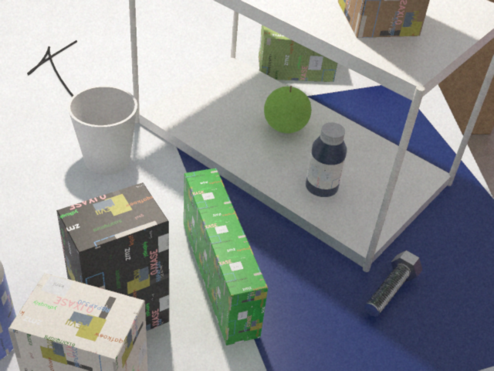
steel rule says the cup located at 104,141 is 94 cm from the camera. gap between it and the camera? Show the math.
Distance = 94.0 cm, as given
So the depth is 94.0 cm.
